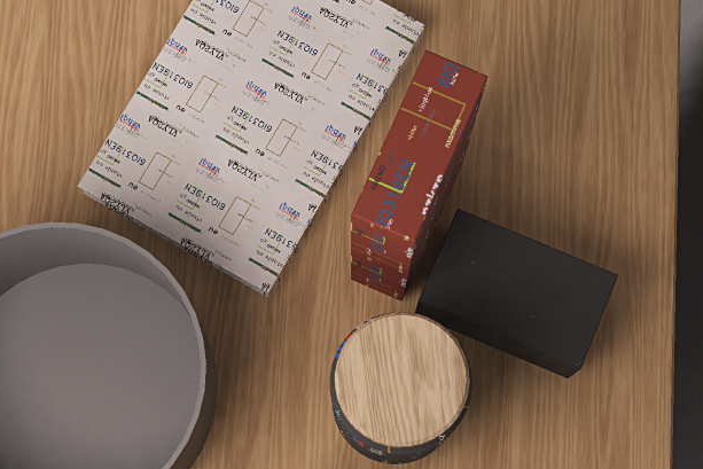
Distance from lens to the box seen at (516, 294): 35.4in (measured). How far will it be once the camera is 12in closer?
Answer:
23.4in.
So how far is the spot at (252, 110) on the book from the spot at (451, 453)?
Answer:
~10.7in.
